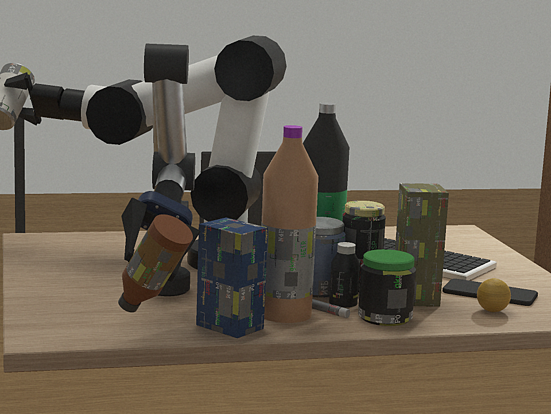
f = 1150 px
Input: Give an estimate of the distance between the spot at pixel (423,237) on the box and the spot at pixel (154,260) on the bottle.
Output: From the spot at pixel (423,237) on the box to the spot at pixel (154,260) on the bottle it is 0.55 metres.
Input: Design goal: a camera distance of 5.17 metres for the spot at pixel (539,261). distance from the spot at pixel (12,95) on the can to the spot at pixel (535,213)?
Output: Straight-line distance, the spot at pixel (12,95) on the can to the spot at pixel (535,213): 4.62 metres.
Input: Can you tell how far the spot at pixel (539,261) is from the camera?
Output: The distance from the camera to the spot at pixel (539,261) is 5.08 metres.
